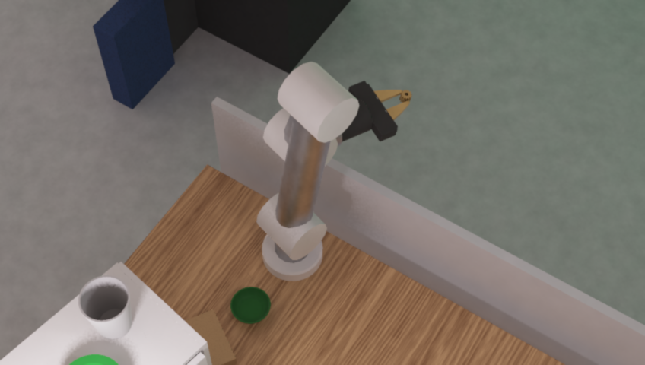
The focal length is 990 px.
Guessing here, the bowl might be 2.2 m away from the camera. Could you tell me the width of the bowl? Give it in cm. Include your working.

Depth ≈ 201.6 cm
Edges: (230, 305), (270, 305)
Span in the image = 270 − 230 = 40 px
True span = depth × span in the image ÷ focal length = 201.6 × 40 ÷ 990 = 8.1 cm
